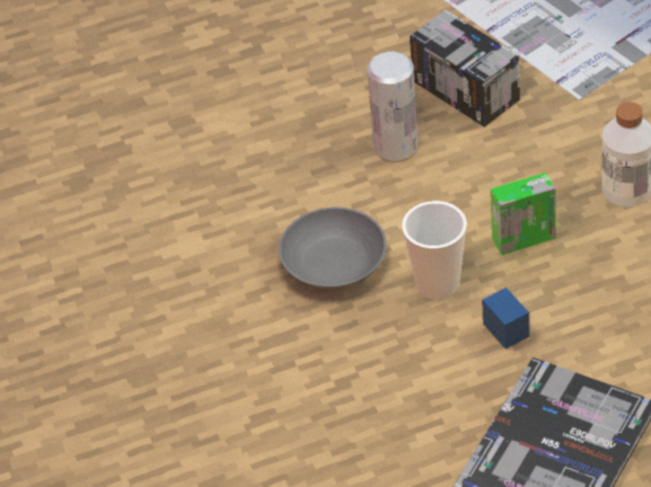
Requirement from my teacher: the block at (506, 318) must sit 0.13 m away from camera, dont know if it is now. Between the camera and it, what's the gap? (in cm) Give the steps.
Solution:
Actual size ≈ 6.1 cm
Endpoints: (487, 297), (524, 338)
Size in the image = sqrt((524 - 487)^2 + (338 - 297)^2) = 55 px
Focal length ≈ 2630 px
Distance from the camera = focal length * actual size / size in the image = 2630 * 6.1 / 55 = 291.7 cm
